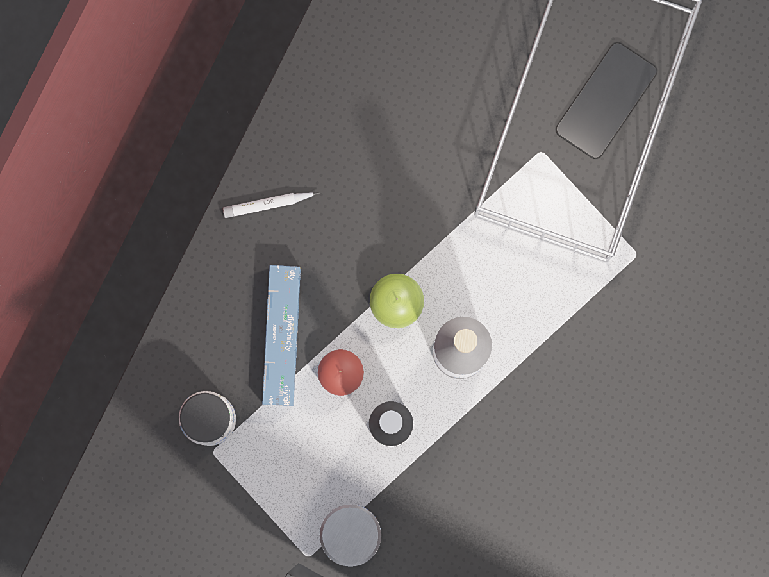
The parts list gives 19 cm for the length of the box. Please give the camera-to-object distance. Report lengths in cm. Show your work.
Actual size: about 19.0 cm, as given
Opposite edges: (278, 404), (285, 266)
Size in pixels = sqrt((285 - 278)^2 + (404 - 266)^2) = 138 px
Focal length: about 2600 px
Distance = focal length * actual size / size in pixels = 2600 * 19.0 / 138 = 358.0 cm
